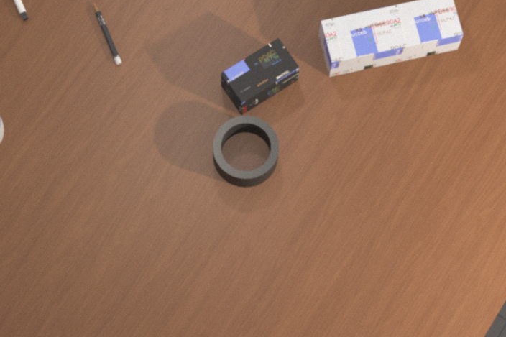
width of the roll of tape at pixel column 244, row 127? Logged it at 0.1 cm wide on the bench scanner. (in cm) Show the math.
0.1 cm can't be right, so I'll go by the picture.
Distance ≈ 258.0 cm
Endpoints: (213, 151), (278, 151)
Span in pixels = 278 - 213 = 65 px
Focal length ≈ 1700 px
Actual span = distance × span in pixels / focal length = 258.0 × 65 / 1700 = 9.9 cm
